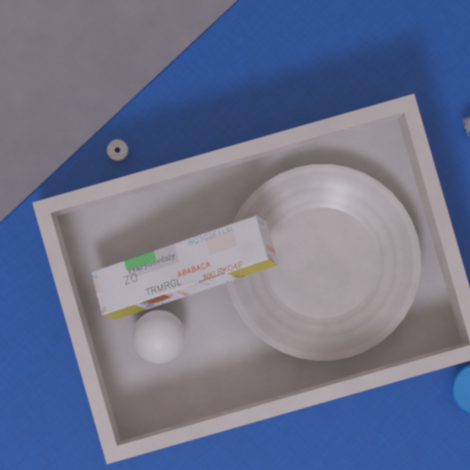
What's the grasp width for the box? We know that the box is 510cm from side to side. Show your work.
510cm can't be right, so I'll go by the picture.
Depth: about 195.6 cm
Endpoints: (176, 243), (193, 293)
Apparent size = sqrt((193 - 176)^2 + (293 - 243)^2) = 53 px
Focal length: about 2030 px
Actual size = depth * apparent size / focal length = 195.6 * 53 / 2030 = 5.1 cm
